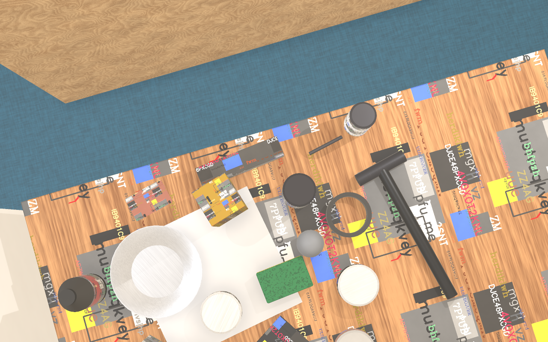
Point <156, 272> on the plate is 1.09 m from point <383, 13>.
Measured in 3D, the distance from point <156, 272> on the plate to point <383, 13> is 1.09 m.
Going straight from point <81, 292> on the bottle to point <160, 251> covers 0.19 m.
